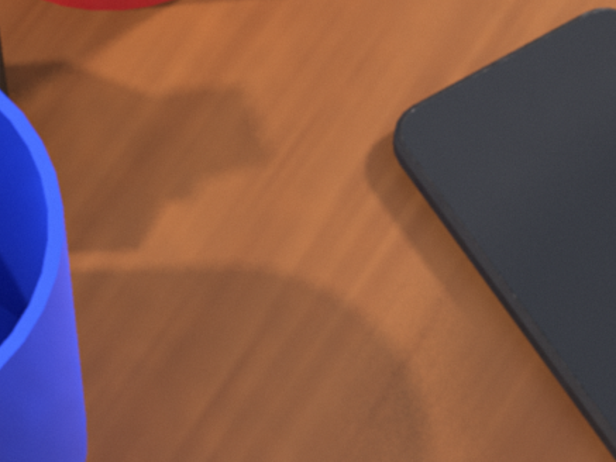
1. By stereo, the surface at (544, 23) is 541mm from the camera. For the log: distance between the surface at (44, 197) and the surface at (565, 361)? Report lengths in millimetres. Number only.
125
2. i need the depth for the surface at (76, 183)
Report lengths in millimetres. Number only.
520
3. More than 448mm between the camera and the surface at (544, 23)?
Yes
